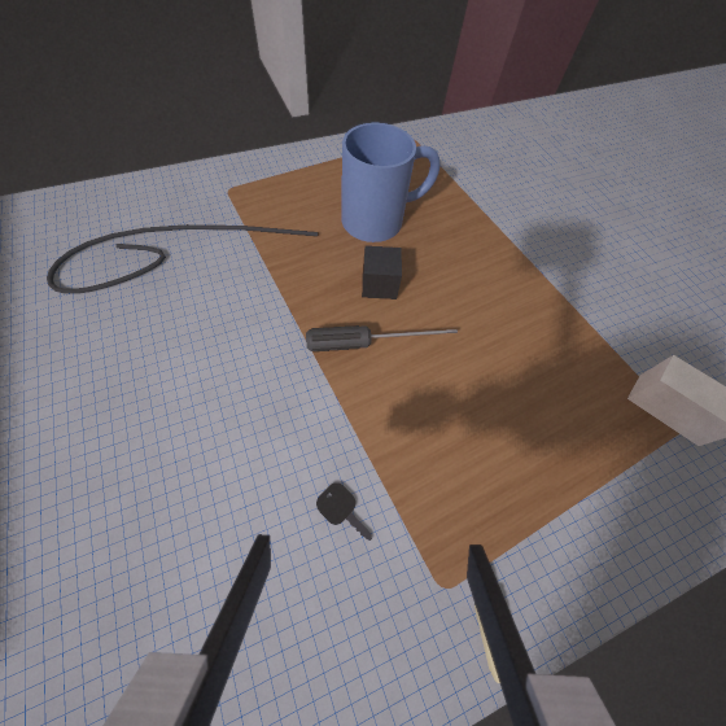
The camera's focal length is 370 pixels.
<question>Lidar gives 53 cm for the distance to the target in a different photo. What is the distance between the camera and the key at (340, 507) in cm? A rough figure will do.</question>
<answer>About 27 cm from the camera.</answer>
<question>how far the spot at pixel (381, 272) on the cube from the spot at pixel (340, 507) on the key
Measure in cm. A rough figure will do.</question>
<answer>My estimate is 20 cm.</answer>
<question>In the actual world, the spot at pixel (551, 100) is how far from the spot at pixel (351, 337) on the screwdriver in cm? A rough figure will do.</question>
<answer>approx 53 cm</answer>
